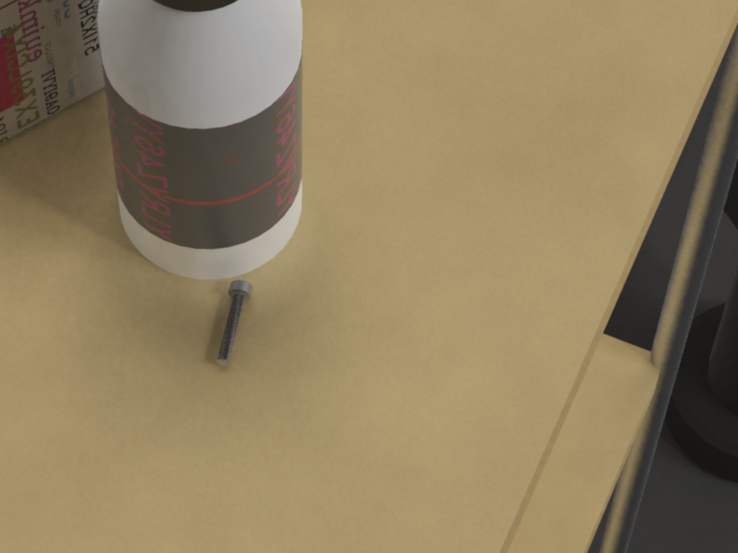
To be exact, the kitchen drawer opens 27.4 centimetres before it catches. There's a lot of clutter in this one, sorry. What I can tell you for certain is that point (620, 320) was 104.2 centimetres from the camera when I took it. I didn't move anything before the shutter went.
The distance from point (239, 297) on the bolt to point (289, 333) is 1.2 centimetres.
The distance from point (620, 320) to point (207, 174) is 59 centimetres.
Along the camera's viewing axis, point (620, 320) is 104.2 centimetres out.
